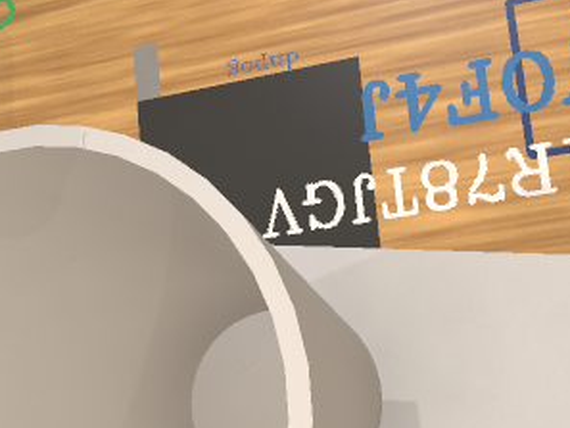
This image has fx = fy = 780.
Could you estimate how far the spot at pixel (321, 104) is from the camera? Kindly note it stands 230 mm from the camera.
The z-distance from the camera to the spot at pixel (321, 104) is 230 mm.
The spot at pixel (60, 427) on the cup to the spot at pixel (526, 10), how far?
Straight-line distance, the spot at pixel (60, 427) on the cup to the spot at pixel (526, 10): 161 mm.
